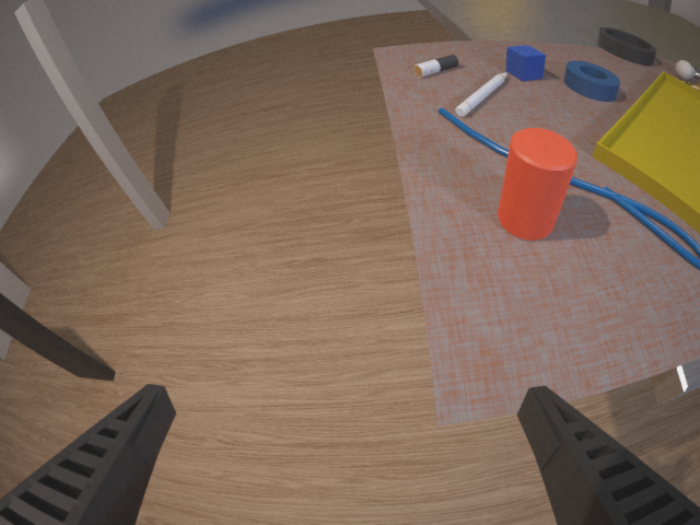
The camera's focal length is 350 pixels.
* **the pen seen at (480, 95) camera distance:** 26.3 centimeters
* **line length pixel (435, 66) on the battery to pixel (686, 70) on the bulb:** 39.3 centimeters
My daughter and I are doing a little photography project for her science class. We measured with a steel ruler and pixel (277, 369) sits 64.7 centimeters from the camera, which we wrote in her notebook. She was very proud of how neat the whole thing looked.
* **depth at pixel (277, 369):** 64.7 centimeters
